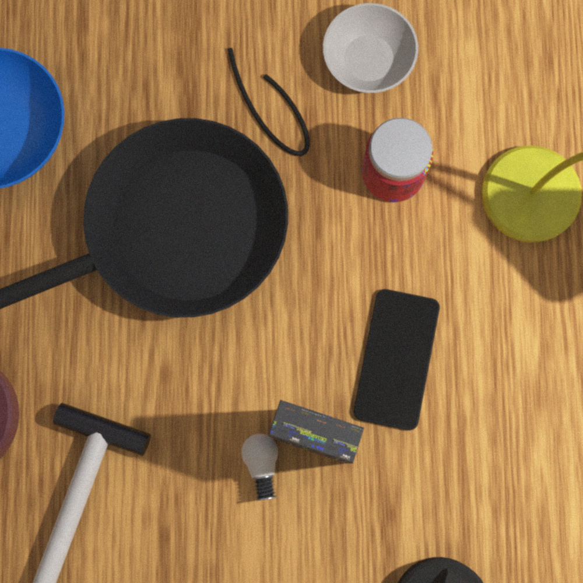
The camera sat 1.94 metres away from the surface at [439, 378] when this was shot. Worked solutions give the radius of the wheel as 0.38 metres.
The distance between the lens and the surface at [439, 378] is 1.94 metres.
